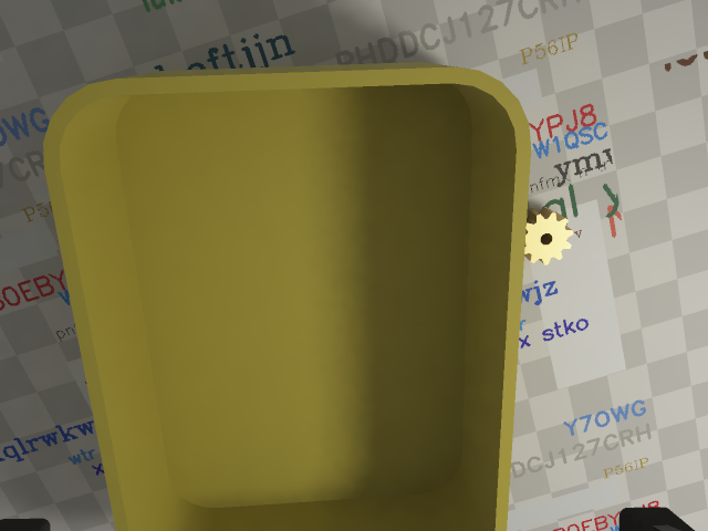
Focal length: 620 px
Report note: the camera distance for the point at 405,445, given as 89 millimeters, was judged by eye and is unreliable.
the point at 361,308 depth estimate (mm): 391
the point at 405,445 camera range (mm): 427
